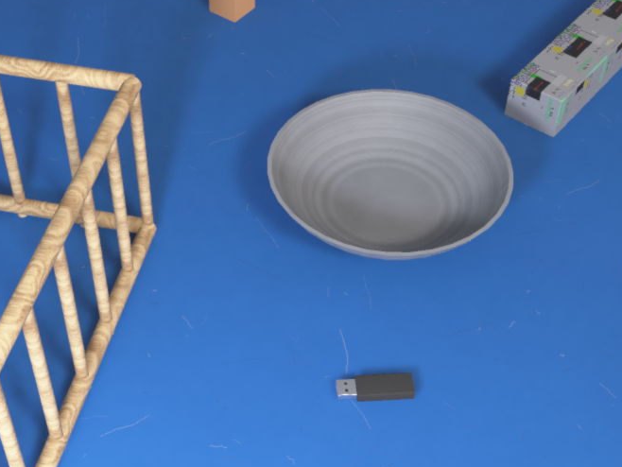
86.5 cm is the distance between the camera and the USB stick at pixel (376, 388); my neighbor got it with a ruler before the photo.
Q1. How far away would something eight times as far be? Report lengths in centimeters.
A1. 692 cm

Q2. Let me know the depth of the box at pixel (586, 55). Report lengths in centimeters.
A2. 111.8 cm

